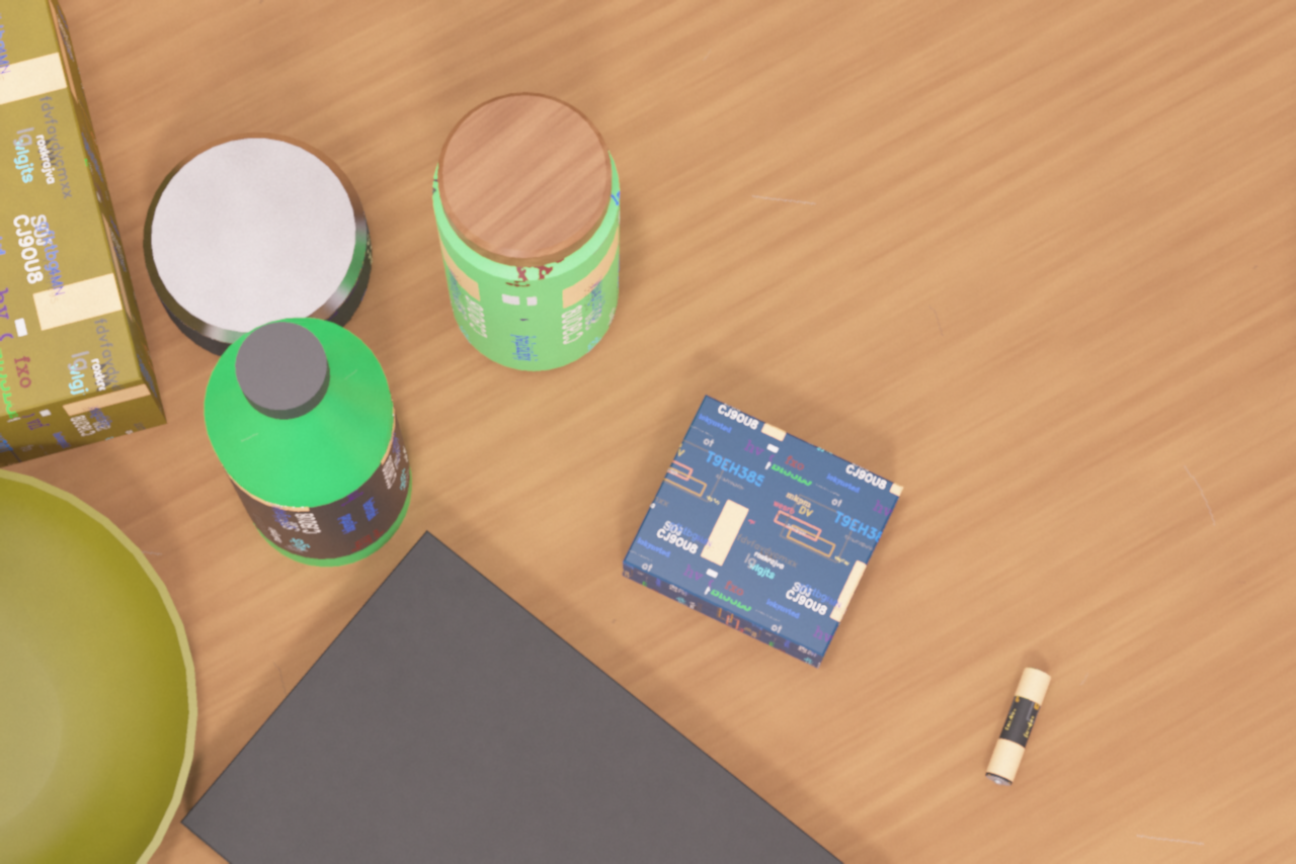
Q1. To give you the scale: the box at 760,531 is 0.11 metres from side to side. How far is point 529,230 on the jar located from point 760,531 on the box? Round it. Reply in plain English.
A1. Straight line: 0.22 metres.

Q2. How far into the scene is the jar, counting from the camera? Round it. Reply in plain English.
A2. It's 1.37 metres away.

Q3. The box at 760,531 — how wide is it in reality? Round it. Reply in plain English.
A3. It's 0.11 metres.

